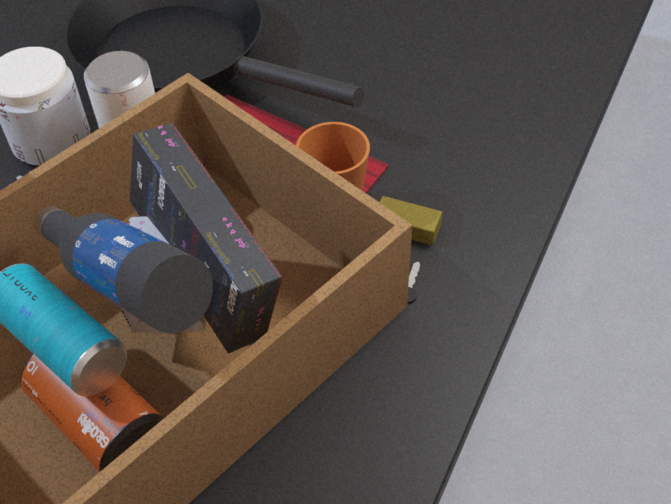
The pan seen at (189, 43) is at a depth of 1.135 metres.
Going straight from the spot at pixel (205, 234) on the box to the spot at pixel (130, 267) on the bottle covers 0.081 metres.
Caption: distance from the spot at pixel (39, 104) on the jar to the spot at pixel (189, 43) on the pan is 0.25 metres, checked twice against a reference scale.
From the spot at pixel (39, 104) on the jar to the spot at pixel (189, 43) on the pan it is 0.25 metres.
